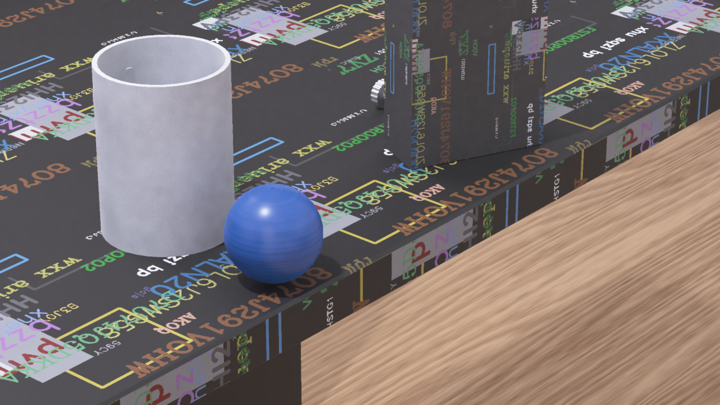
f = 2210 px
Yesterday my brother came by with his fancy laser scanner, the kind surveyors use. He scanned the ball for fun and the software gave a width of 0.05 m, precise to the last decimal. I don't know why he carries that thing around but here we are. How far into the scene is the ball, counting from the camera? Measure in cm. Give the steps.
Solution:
Actual span ≈ 5.0 cm, as given
Opposite edges: (224, 234), (323, 234)
Apparent span = 323 - 224 = 99 px
Depth = focal length * actual span / apparent span = 2210 * 5.0 / 99 = 111.6 cm
